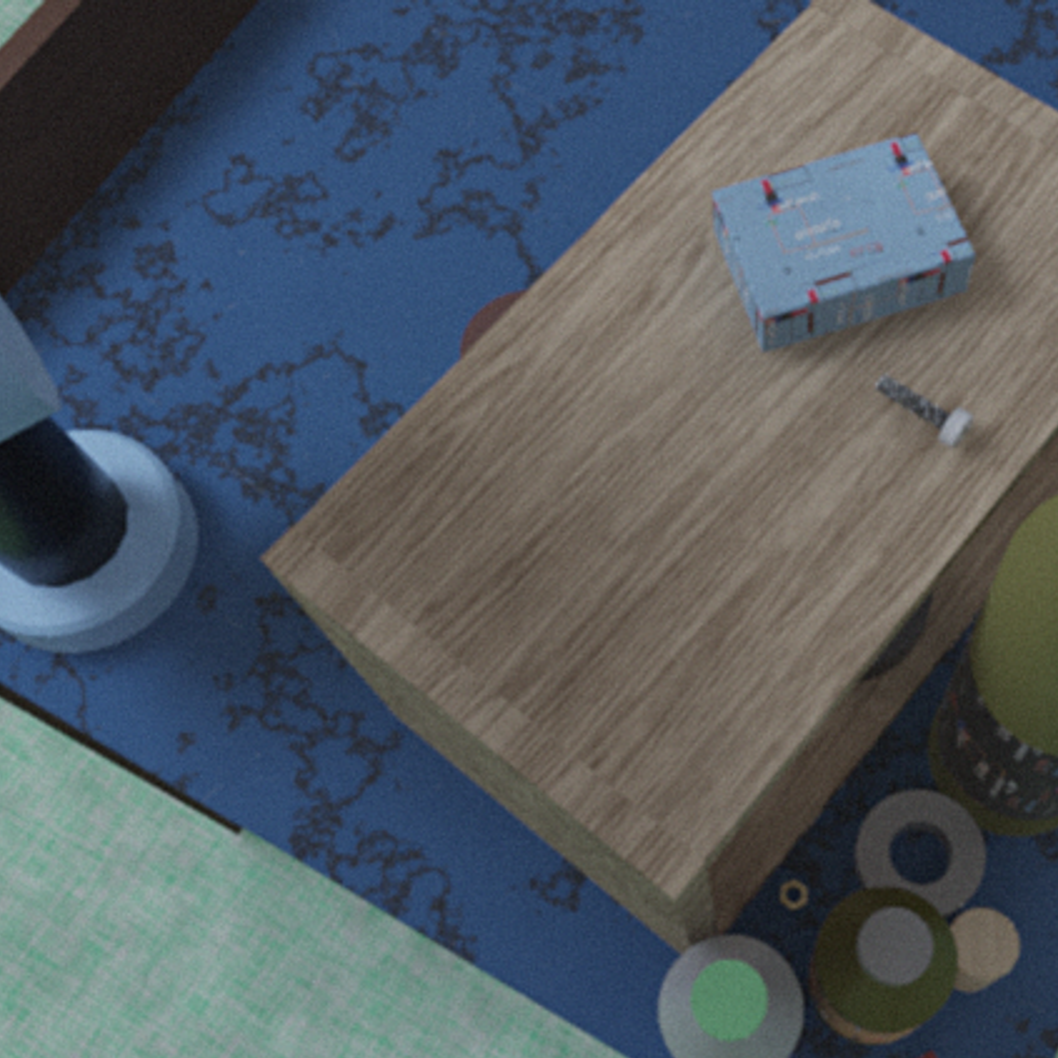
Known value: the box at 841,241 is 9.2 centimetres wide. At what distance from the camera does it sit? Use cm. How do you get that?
Real size ≈ 9.2 cm, as given
Opposite edges: (732, 273), (950, 207)
Apparent size = √((950 − 732)² + (273 − 207)²) = 228 px
Focal length ≈ 1380 px
Depth = focal length × real size ÷ apparent size = 1380 × 9.2 ÷ 228 = 55.7 cm
